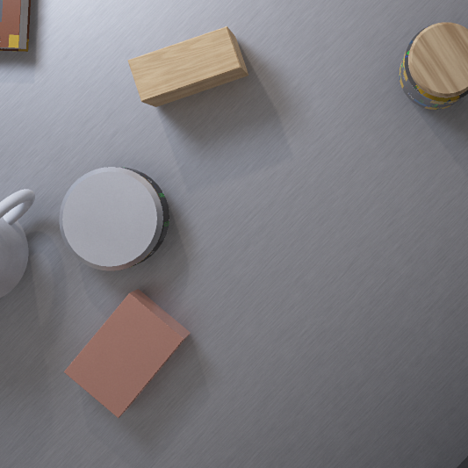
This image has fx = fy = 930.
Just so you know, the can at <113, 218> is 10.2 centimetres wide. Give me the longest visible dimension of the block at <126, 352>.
10.2 centimetres
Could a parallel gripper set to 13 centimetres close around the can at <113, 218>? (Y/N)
Y
